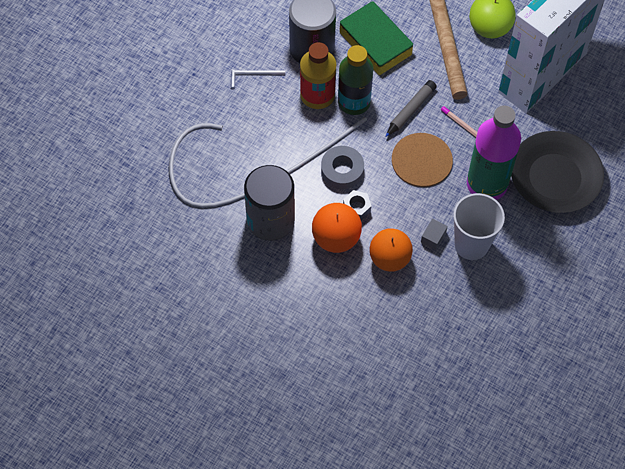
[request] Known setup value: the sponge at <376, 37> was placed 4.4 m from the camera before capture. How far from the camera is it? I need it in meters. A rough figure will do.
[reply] 4.4 m
